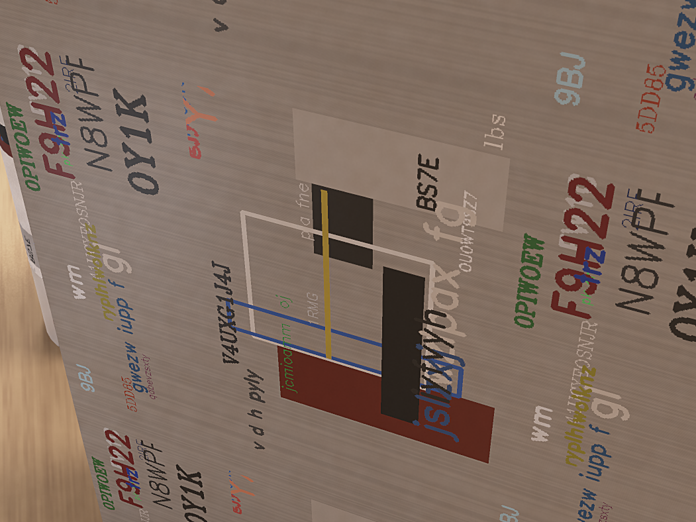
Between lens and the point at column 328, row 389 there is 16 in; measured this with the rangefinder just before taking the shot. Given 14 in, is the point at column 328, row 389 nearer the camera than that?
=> No
